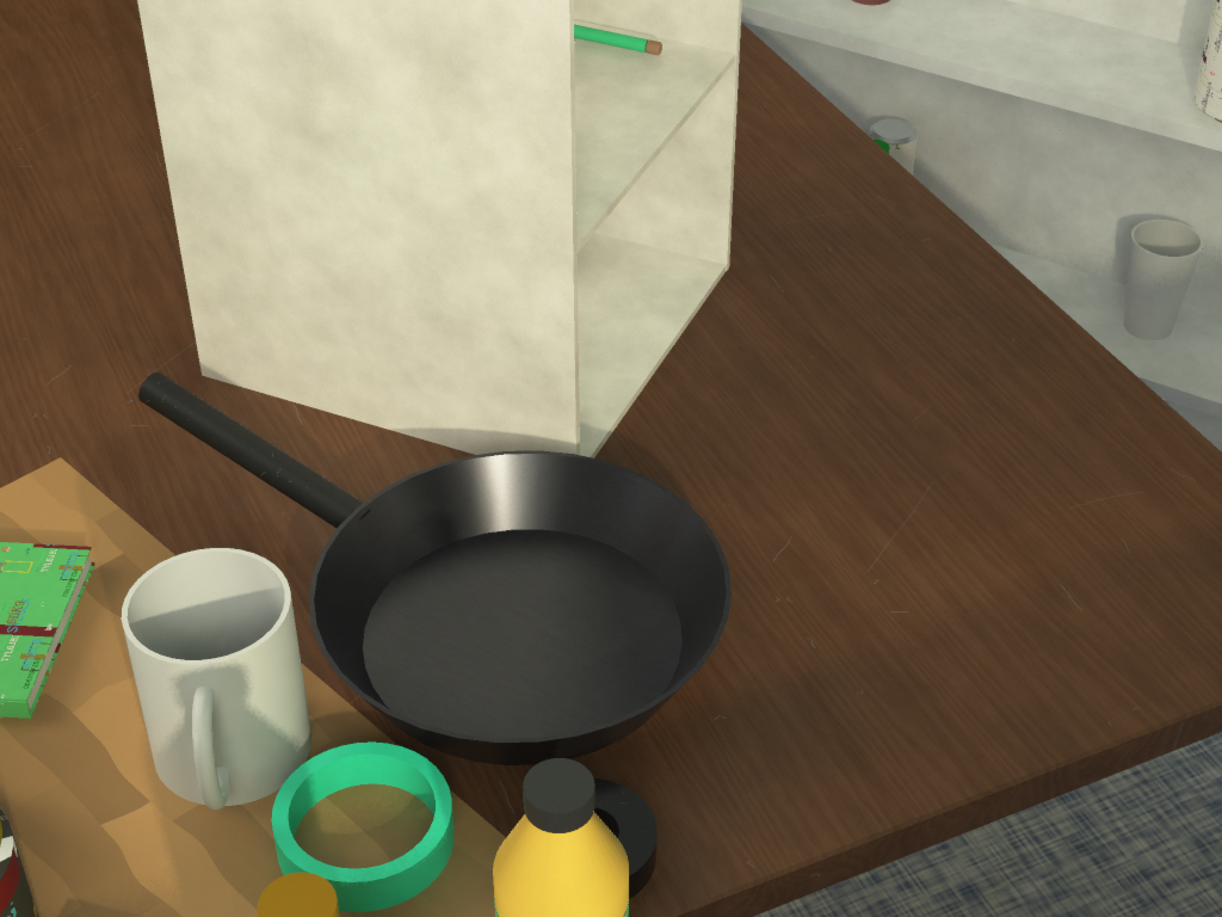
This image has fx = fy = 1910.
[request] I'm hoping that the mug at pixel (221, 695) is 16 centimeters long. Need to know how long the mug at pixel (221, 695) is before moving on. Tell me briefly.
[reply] The true length of the mug at pixel (221, 695), not its pixel size, is 13.8 centimeters.
